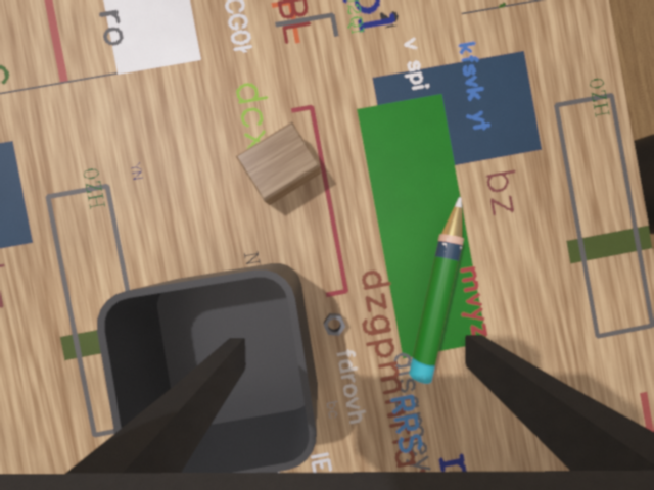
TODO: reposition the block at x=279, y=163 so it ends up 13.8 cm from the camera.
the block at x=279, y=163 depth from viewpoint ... 16.3 cm
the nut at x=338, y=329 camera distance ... 18 cm
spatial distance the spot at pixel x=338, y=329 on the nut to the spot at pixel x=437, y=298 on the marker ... 6.8 cm
